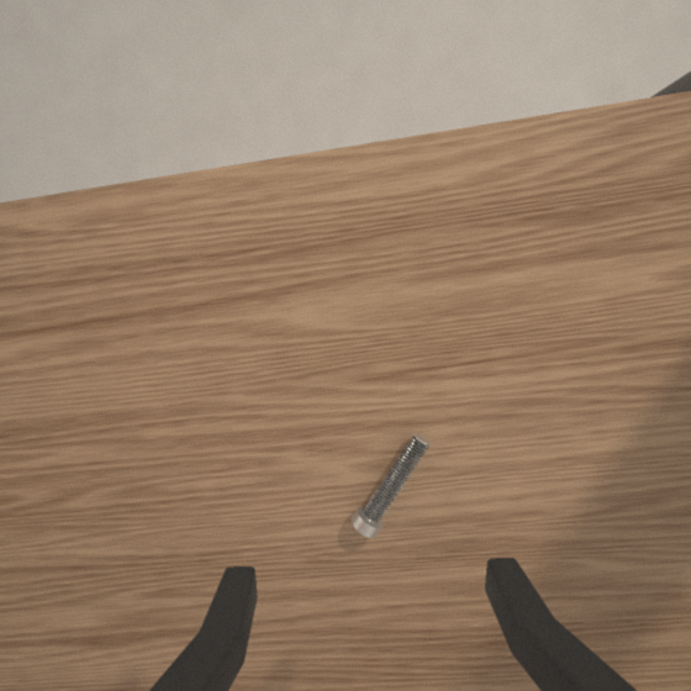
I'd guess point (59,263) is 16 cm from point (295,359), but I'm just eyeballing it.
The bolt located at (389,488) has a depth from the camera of 26.4 cm.
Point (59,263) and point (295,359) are 15.4 cm apart.
